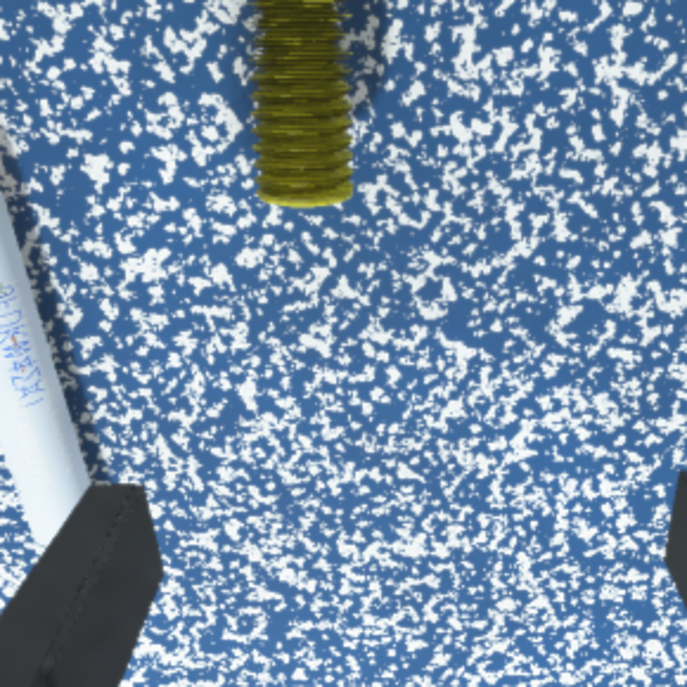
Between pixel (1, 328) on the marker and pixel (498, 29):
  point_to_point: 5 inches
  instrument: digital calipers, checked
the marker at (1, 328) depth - 6 inches.
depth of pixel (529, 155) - 6 inches.
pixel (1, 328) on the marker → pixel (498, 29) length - 5 inches.
